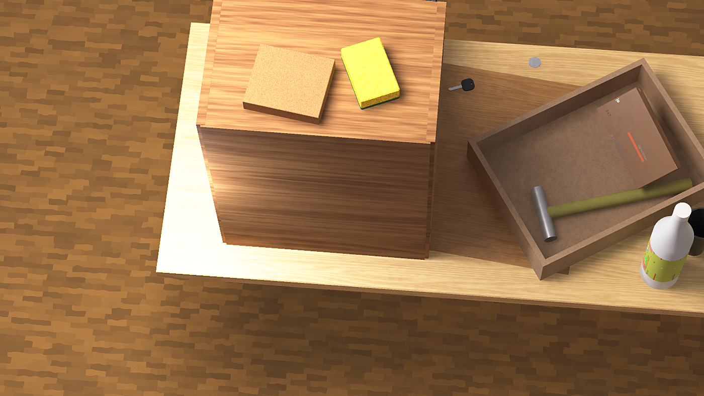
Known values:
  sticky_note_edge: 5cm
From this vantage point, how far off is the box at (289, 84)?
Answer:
approximately 298cm
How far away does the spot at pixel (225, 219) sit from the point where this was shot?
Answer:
approximately 335cm
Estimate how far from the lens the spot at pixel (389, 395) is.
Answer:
approximately 398cm
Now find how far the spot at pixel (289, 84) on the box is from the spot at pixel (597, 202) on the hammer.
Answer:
approximately 78cm
